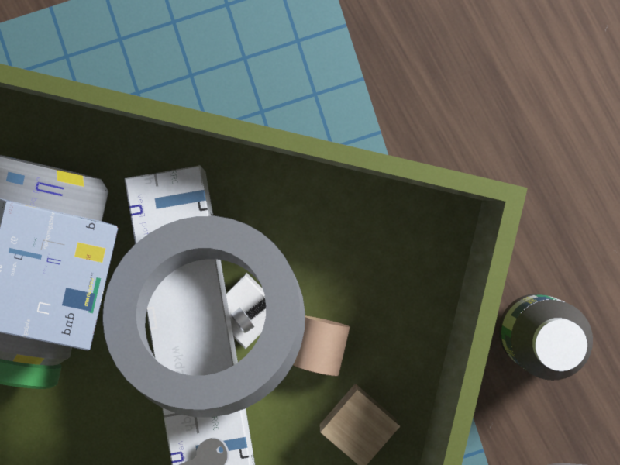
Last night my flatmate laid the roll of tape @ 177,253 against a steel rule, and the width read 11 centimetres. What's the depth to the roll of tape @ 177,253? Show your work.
Actual size ≈ 11.0 cm (from the question)
Endpoints: (116, 365), (291, 269)
Apparent size = √((291 - 116)² + (365 - 269)²) = 200 px
Focal length ≈ 1690 px
Depth = focal length · actual size / apparent size = 1690 · 11.0 / 200 = 93.0 cm
